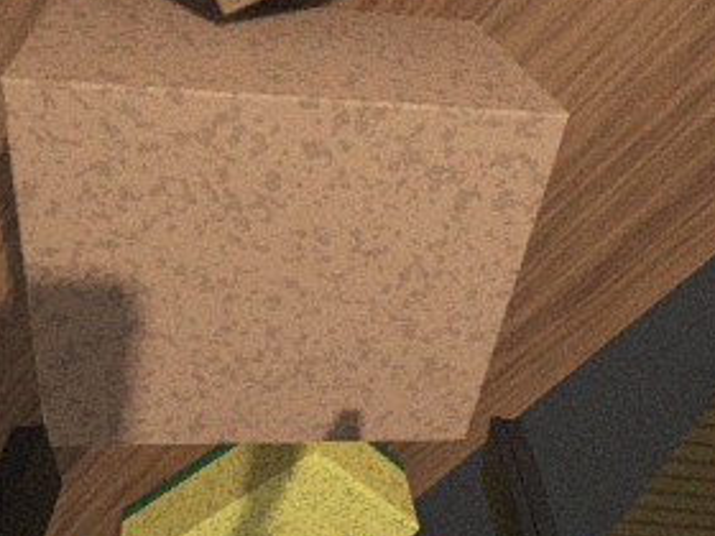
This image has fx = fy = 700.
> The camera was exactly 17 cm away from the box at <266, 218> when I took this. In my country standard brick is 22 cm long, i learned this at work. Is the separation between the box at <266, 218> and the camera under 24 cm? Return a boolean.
true
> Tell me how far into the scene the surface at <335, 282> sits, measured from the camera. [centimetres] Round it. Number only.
18
